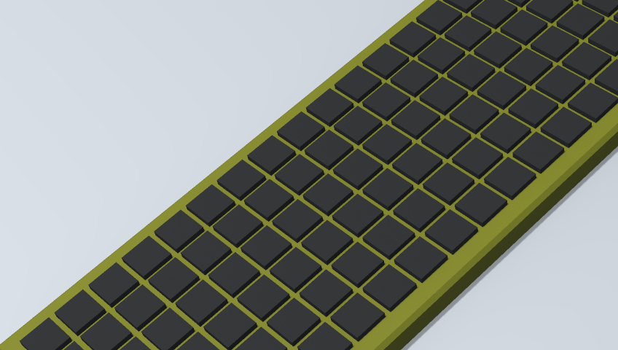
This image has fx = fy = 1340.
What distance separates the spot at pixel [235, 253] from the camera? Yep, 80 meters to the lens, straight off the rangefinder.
80 meters can't be right. It looks like about 0.585 meters.

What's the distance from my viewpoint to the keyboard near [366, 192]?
Depth: 0.595 meters.

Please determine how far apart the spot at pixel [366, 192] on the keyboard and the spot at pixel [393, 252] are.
The distance is about 0.036 meters.

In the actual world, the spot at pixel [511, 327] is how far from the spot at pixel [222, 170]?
The distance is about 0.155 meters.

